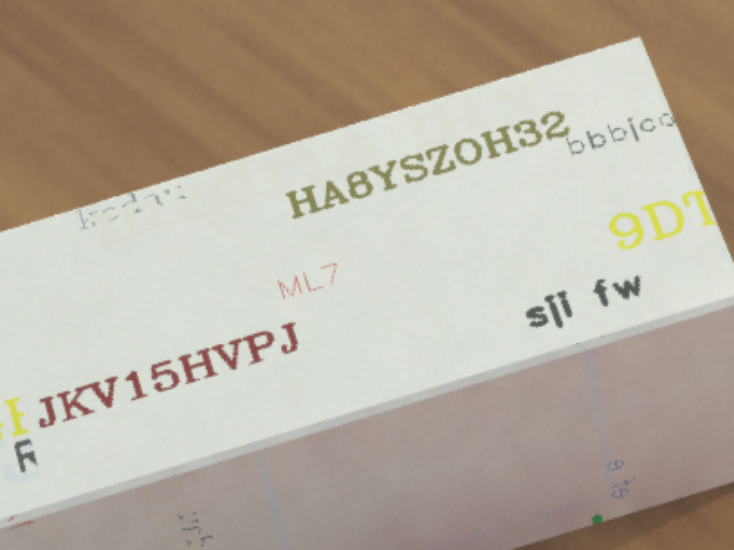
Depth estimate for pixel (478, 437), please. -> 20.4 in from the camera.
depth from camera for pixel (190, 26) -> 23.6 in or so.
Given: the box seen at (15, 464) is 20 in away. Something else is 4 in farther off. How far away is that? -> It works out to 24 in.
